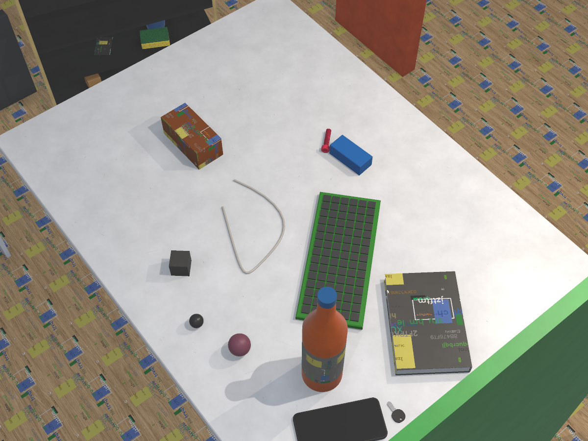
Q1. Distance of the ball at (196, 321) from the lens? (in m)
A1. 1.52

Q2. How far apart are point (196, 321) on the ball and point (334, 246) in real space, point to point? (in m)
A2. 0.32

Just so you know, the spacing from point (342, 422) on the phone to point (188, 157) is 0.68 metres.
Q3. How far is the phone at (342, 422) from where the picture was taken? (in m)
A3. 1.43

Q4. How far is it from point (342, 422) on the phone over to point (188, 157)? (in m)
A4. 0.68

